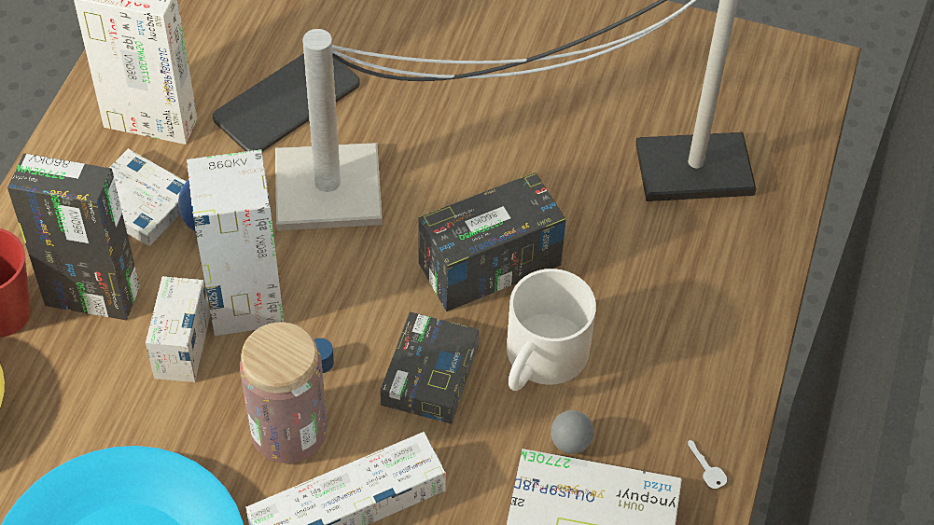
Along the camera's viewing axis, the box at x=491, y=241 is 5.4 feet out.
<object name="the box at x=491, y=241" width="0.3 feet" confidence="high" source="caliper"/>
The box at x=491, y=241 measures 0.3 feet across.
